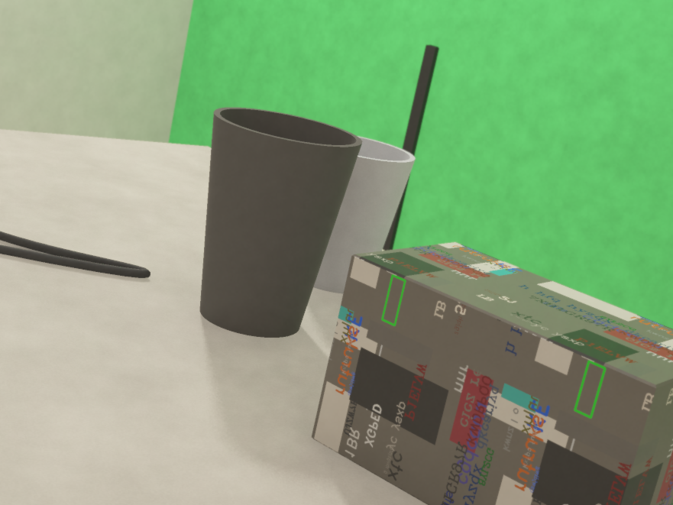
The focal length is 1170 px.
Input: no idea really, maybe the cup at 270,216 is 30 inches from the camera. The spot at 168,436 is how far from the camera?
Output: 17.7 inches
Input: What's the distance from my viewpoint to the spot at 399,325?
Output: 17.4 inches
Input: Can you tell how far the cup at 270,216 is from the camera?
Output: 21.7 inches
